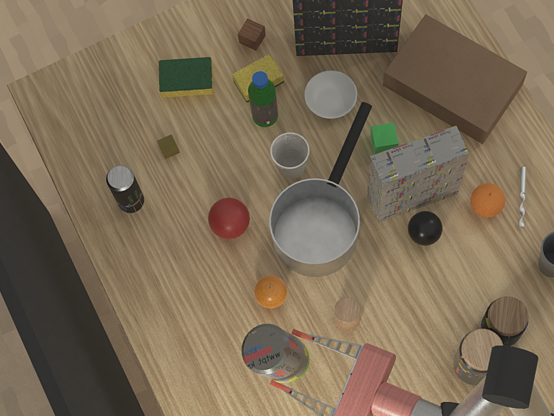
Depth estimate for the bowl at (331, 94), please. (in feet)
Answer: 7.8 feet
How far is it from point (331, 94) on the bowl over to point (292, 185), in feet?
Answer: 0.8 feet
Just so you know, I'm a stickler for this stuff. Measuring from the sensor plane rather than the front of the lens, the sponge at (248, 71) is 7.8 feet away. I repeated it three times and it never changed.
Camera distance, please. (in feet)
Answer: 7.8 feet
